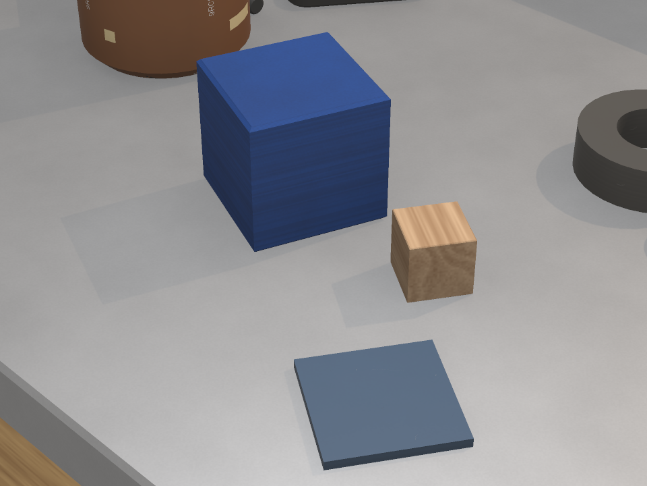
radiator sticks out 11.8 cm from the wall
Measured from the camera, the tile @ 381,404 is 44 cm away.
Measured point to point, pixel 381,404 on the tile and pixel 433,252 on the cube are 6.3 cm apart.
